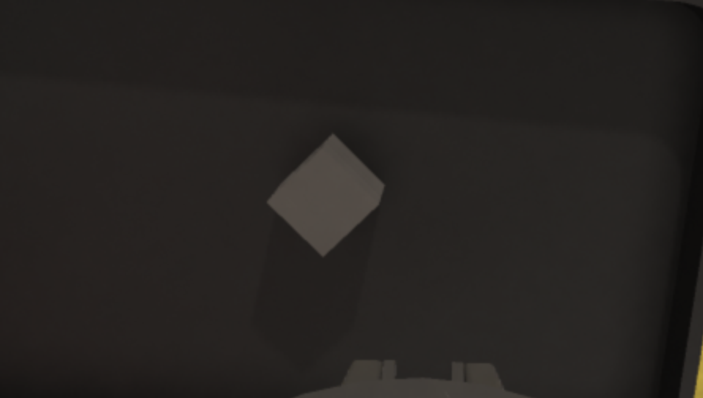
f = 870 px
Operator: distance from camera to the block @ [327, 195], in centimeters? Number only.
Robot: 31.4
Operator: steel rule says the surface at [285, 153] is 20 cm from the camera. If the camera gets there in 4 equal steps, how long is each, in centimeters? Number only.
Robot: 5
